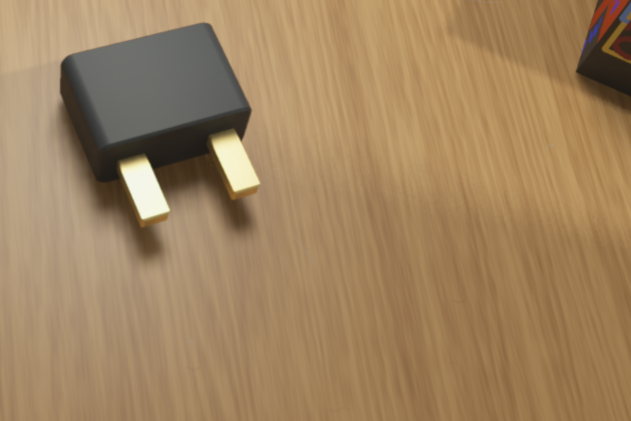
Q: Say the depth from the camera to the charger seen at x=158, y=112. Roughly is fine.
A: About 25 cm
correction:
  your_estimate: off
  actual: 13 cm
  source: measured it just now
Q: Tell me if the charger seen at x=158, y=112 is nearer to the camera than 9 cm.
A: No
